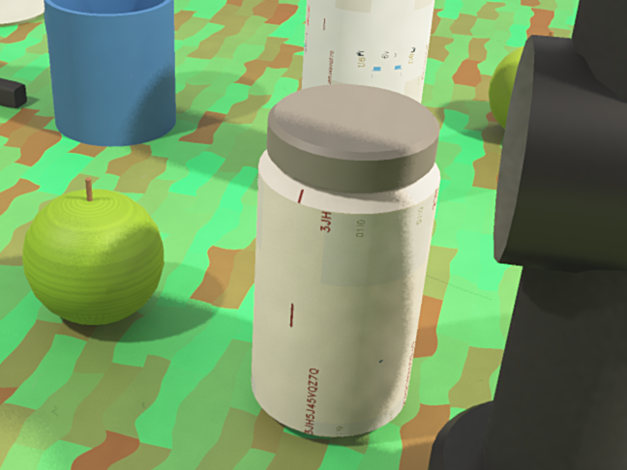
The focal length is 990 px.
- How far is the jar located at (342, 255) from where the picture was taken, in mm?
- 332 mm
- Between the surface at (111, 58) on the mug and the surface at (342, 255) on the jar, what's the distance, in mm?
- 279 mm
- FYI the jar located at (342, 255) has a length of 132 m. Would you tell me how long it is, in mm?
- Roughly 132 mm. The 132 m figure must have the wrong number or unit.
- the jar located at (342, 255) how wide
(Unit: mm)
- 61 mm
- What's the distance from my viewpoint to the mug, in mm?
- 557 mm
